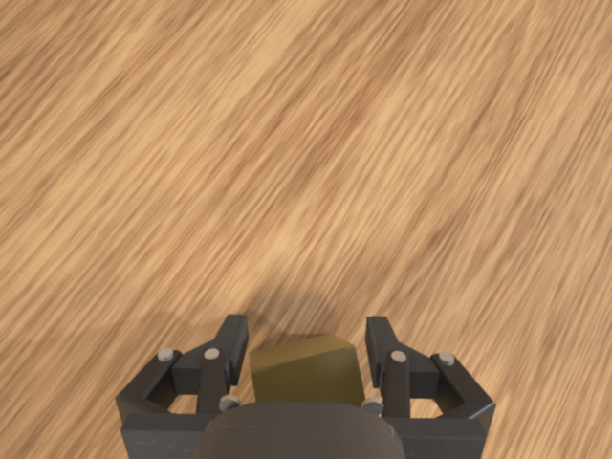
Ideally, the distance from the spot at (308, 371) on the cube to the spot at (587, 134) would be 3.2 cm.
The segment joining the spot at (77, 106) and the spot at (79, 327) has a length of 9.2 cm.
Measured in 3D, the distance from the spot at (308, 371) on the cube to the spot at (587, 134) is 19.5 cm.
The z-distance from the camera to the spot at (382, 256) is 17.2 cm.
